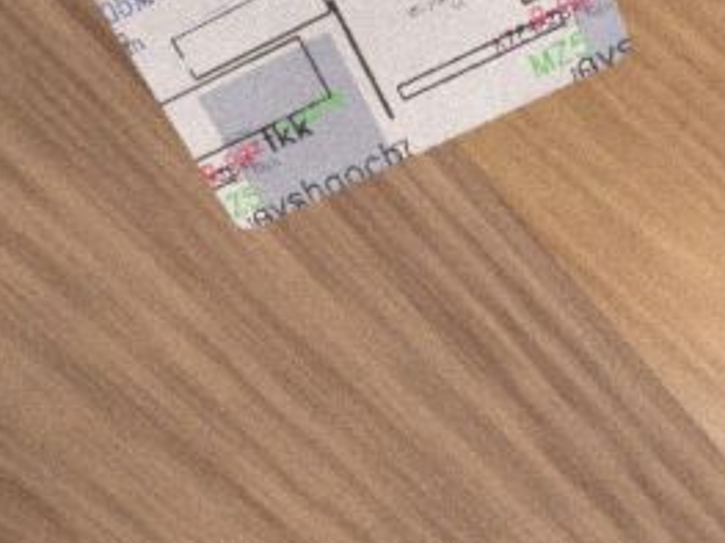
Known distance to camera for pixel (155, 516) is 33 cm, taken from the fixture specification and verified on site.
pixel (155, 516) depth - 33 cm.
